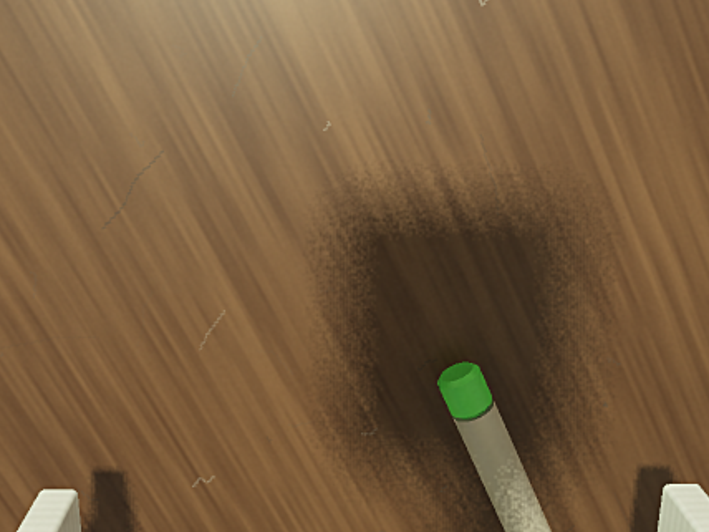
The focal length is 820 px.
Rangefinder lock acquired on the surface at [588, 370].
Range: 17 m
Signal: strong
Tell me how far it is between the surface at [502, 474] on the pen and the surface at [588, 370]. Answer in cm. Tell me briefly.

Close to 2.8 centimetres.

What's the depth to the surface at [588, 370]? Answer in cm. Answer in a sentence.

That 17 m doesn't fit this picture. I'd estimate 16.8 centimetres.

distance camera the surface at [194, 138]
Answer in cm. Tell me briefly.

Close to 15.3 centimetres.

